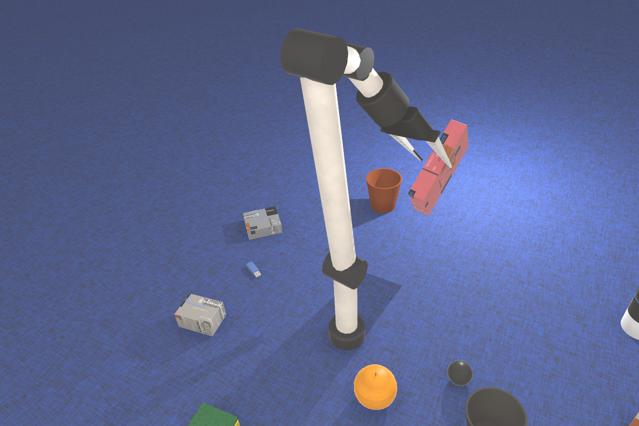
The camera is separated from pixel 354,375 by 89.2 cm.
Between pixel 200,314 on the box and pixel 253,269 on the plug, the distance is 17.4 cm.
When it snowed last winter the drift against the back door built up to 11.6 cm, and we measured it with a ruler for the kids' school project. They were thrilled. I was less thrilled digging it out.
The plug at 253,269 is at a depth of 110 cm.
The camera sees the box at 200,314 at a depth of 96.7 cm.
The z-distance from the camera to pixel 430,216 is 121.8 cm.
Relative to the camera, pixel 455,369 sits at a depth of 84.6 cm.
